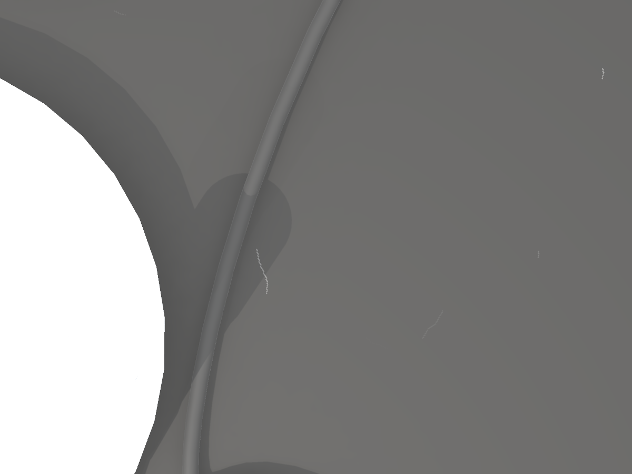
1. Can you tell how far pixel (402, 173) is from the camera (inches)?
17.4
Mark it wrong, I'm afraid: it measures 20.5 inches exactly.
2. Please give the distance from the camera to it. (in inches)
20.5
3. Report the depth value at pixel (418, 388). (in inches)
20.2
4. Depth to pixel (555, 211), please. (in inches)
20.4
